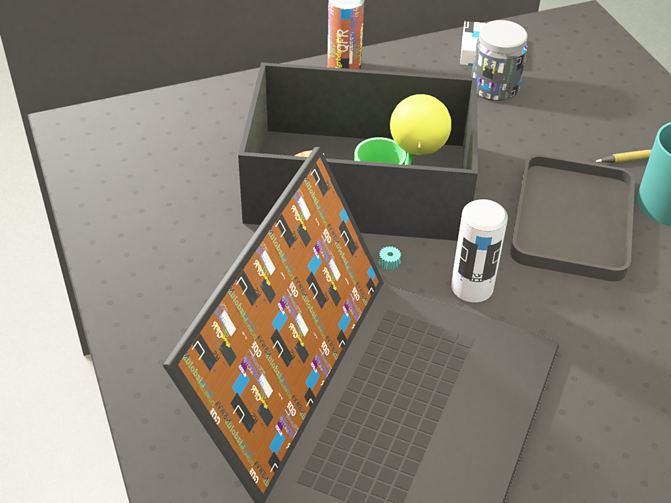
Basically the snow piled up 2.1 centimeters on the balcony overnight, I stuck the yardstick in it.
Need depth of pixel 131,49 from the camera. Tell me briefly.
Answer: About 168.9 centimeters.
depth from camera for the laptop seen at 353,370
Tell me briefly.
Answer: That's 115.3 centimeters.
